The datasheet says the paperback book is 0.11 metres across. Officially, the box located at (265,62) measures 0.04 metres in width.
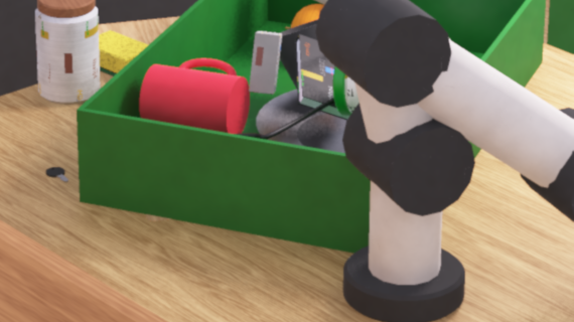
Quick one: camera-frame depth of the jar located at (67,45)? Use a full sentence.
The scene depth at the jar located at (67,45) is 3.67 metres.
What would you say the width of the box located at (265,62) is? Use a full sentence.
The box located at (265,62) measures 0.04 metres across.
